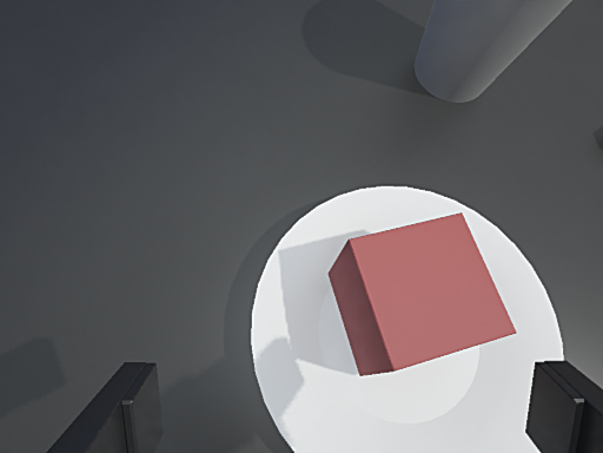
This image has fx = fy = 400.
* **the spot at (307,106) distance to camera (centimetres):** 24.3
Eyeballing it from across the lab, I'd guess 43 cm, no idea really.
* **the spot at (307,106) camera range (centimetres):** 24.3
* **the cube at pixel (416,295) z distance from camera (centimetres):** 14.6
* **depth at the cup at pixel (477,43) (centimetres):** 20.8
